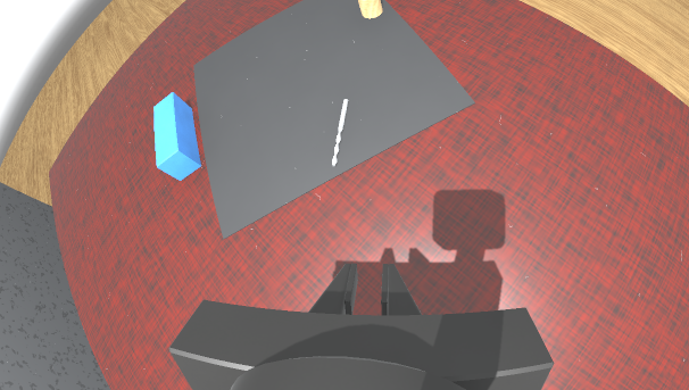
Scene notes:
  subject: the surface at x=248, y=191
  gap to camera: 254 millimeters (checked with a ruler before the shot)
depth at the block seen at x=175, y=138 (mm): 254
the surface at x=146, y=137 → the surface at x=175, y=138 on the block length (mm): 110
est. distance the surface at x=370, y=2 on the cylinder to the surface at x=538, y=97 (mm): 175
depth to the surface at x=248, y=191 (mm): 254
